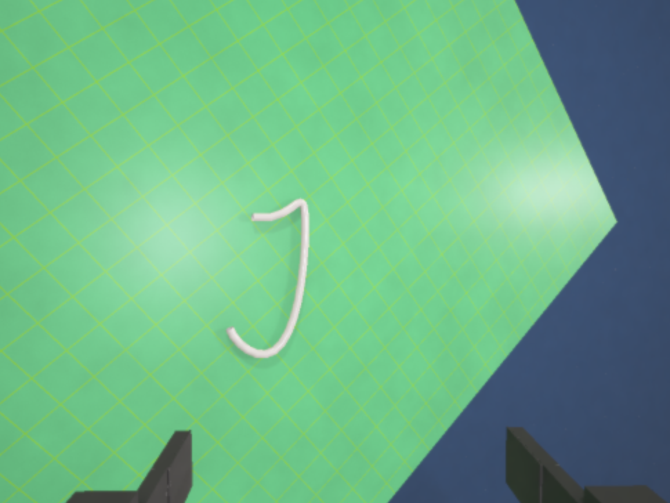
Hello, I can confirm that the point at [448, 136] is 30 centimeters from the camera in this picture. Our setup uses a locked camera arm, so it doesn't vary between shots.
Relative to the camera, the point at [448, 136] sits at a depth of 30 centimeters.
